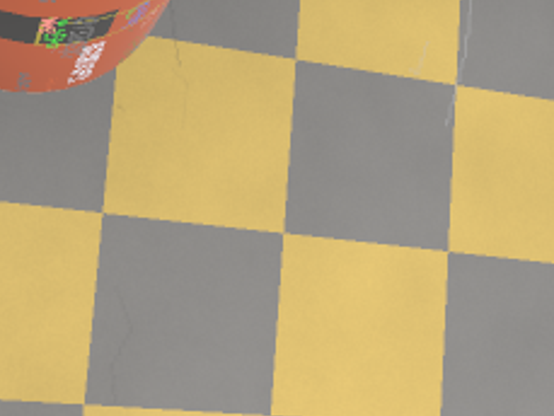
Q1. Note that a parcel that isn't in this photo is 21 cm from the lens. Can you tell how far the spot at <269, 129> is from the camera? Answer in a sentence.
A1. The spot at <269, 129> sits about 26.9 cm away.

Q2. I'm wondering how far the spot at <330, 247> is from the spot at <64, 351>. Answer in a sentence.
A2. My estimate is 6.7 cm.

